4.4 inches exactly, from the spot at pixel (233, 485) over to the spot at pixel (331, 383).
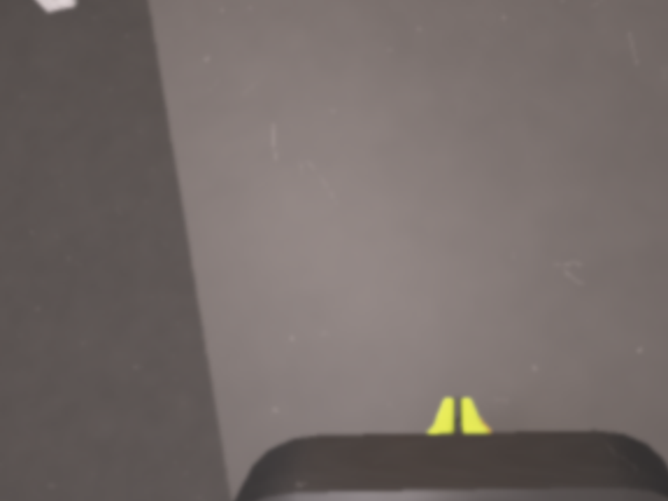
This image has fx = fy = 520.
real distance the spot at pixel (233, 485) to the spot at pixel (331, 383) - 4.4 inches
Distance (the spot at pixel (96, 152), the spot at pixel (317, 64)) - 56.6 inches
